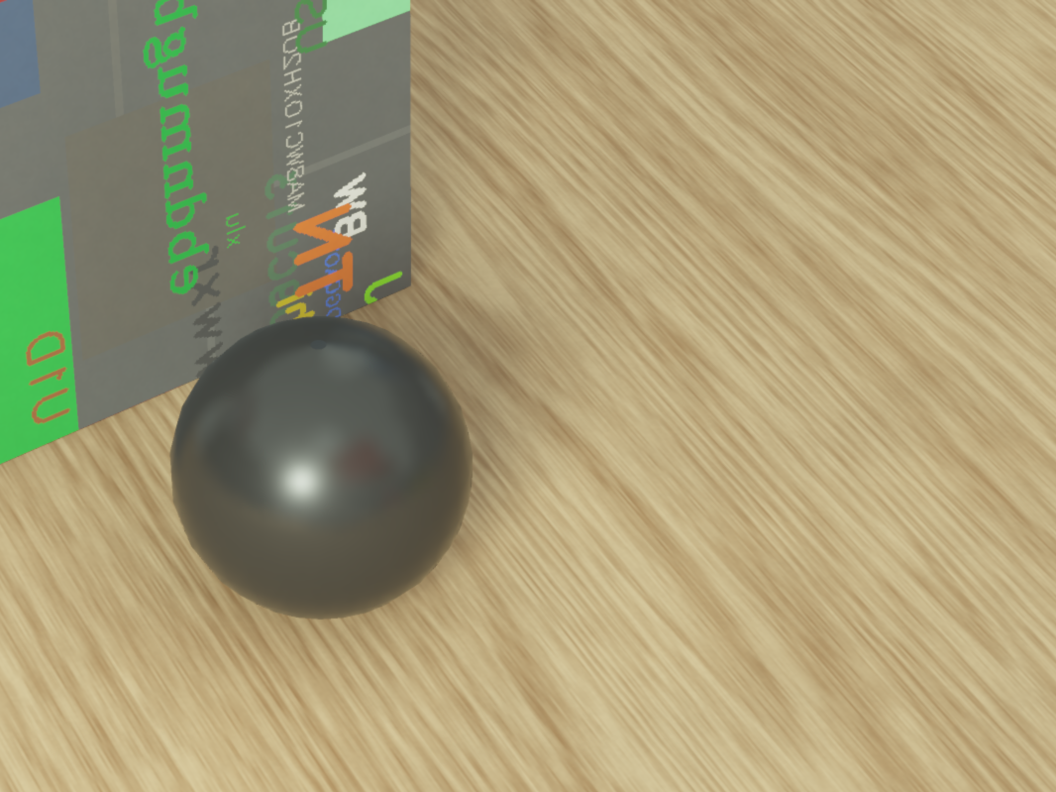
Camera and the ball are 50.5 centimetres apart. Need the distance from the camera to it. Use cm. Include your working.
Distance from the camera = 50.5 cm (your figure)
No estimate is needed, so the answer is 50.5 cm.
